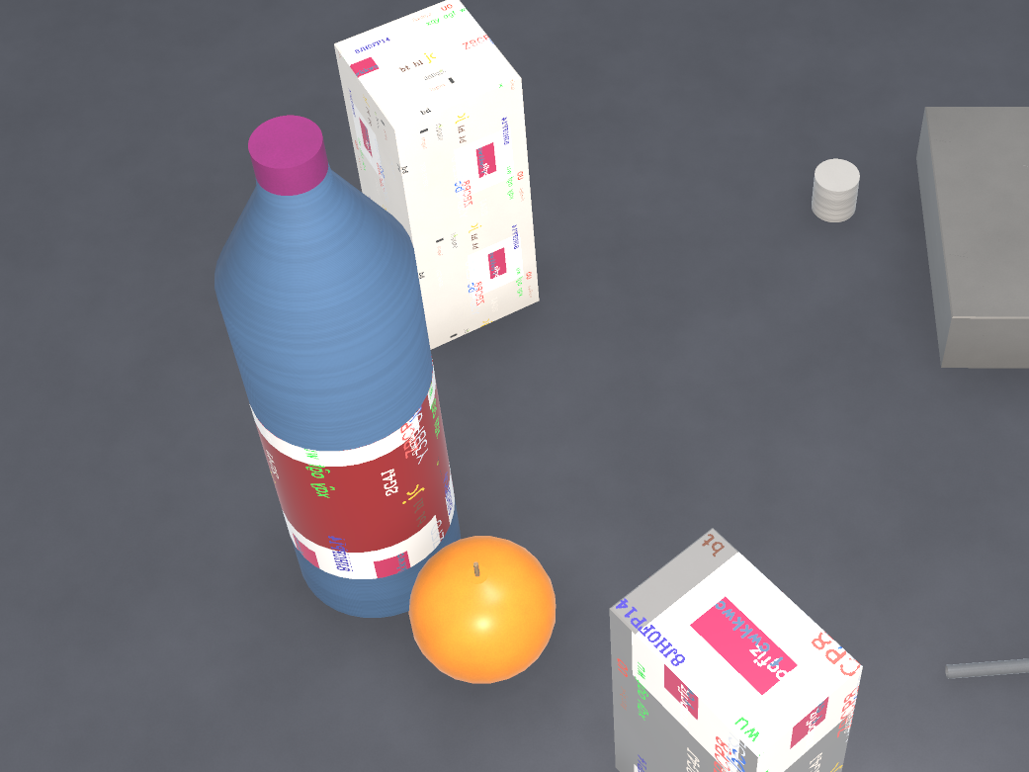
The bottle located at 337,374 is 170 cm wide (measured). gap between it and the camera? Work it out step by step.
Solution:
170 cm can't be right, so I'll go by the picture.
Real span ≈ 8.5 cm
Edges: (247, 393), (428, 337)
Apparent span = √((428 − 247)² + (393 − 337)²) = 189 px
Focal length ≈ 1740 px
Distance from the camera = focal length × real span ÷ apparent span = 1740 × 8.5 ÷ 189 = 78.3 cm
